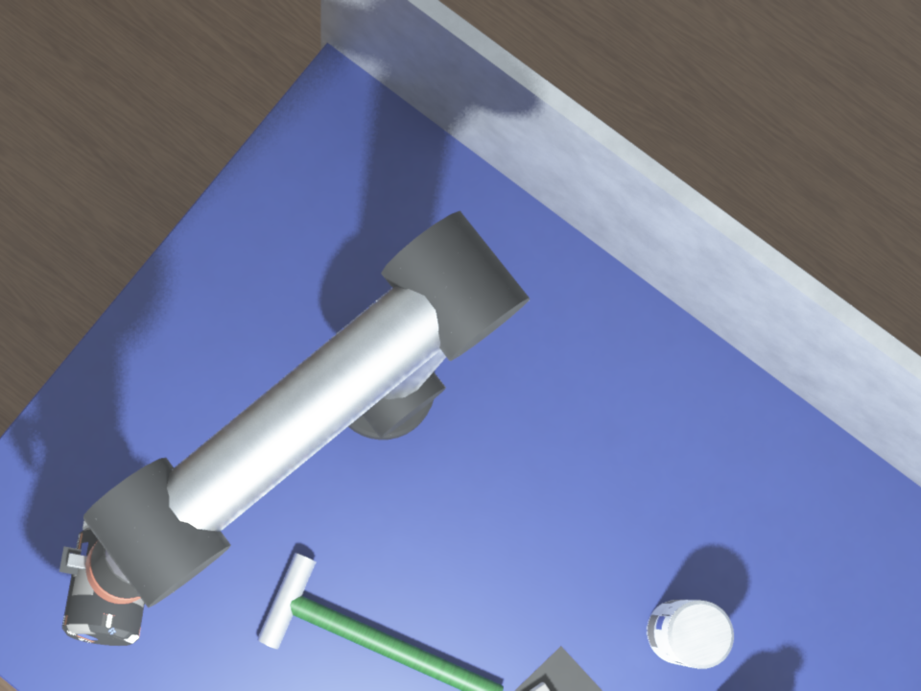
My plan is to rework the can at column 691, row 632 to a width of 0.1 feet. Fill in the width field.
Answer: 0.2 feet, roughly.
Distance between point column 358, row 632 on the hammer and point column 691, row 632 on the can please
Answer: The distance is about 1.2 feet.
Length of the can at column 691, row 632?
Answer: That's around 0.3 feet.
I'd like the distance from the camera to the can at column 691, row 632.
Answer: Around 5.2 feet.
